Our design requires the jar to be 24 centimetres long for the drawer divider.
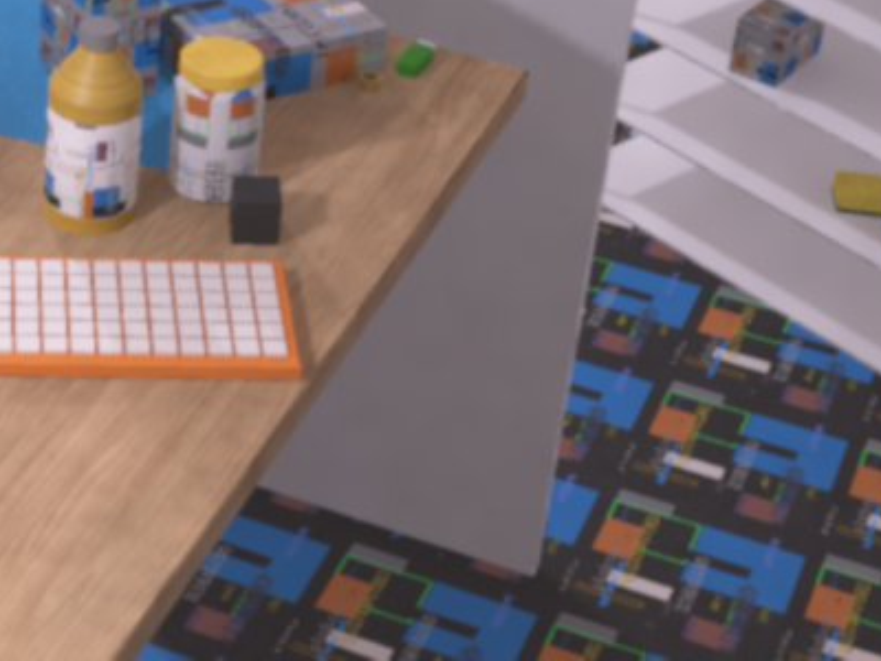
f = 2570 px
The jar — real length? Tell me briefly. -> About 13 centimetres, I think.
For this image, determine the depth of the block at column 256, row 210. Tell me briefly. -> Its depth is about 190 centimetres.
